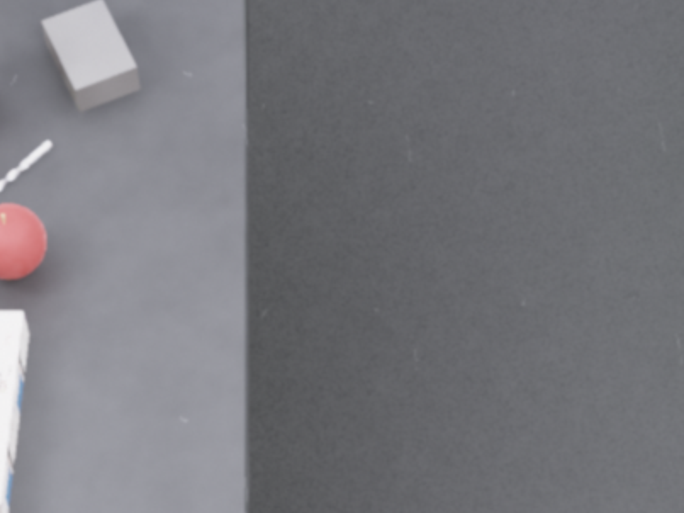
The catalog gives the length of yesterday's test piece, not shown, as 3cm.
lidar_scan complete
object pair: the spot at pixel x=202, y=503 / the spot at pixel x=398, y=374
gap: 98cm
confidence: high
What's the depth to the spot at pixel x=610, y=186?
approximately 400cm
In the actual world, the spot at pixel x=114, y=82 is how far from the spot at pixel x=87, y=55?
approximately 4cm
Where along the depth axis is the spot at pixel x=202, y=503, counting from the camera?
approximately 291cm
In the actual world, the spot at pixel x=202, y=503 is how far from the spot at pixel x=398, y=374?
98cm
